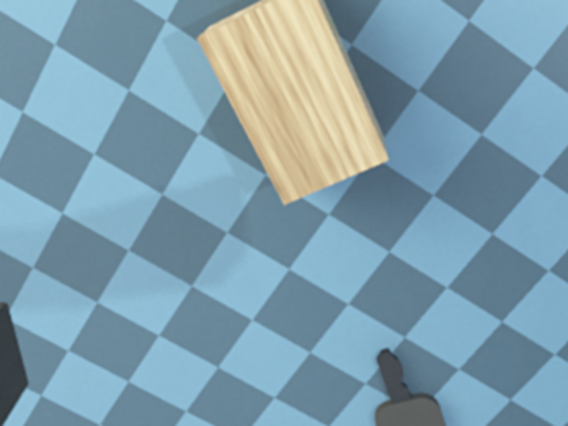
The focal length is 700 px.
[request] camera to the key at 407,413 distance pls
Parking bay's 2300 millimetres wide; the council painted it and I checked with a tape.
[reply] 276 millimetres.
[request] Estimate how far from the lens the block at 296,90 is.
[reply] 209 millimetres.
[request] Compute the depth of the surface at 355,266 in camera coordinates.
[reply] 256 millimetres.
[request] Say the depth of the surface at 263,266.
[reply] 259 millimetres.
